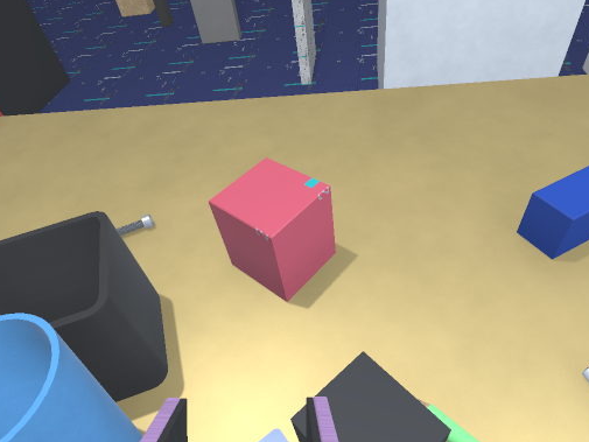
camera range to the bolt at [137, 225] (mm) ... 366
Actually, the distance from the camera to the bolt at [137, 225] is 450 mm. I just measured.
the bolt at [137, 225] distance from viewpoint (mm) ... 450
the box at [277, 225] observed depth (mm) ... 310
